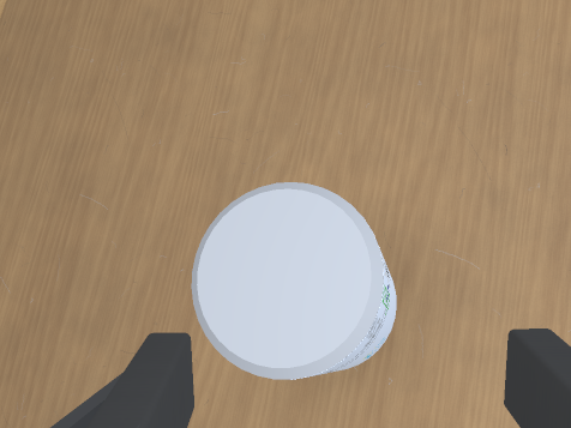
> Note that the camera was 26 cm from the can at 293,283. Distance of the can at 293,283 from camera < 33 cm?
Yes
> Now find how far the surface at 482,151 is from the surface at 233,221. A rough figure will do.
22 cm
